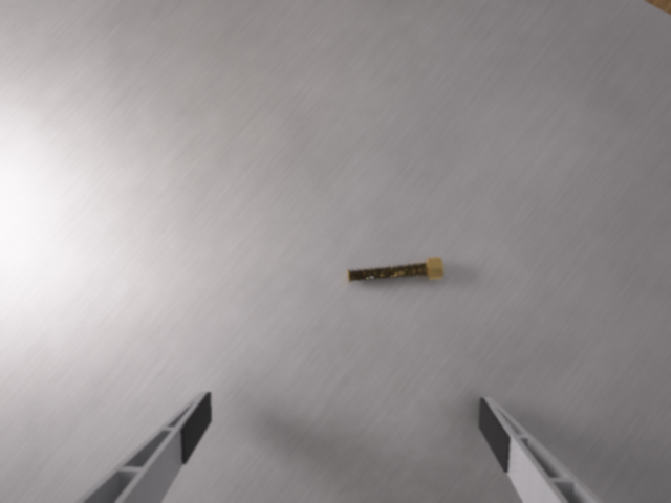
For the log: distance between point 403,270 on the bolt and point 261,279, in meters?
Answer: 0.061
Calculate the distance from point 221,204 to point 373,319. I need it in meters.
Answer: 0.086
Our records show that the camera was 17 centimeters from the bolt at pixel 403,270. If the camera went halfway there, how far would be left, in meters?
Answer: 0.085
